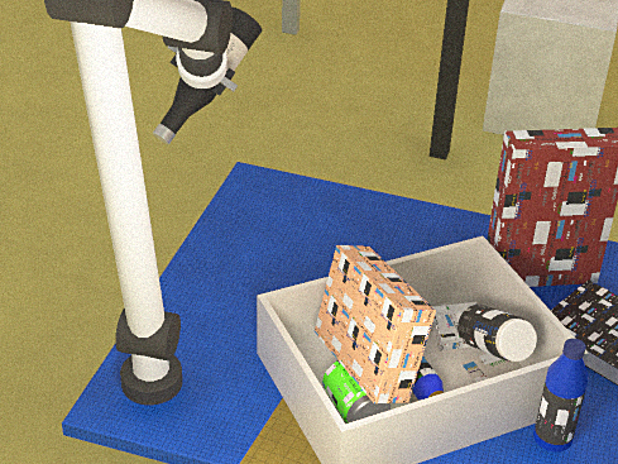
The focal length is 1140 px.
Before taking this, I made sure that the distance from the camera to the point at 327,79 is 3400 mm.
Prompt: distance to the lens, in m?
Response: 3.4 m.

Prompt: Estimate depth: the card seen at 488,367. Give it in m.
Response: 1.61 m.

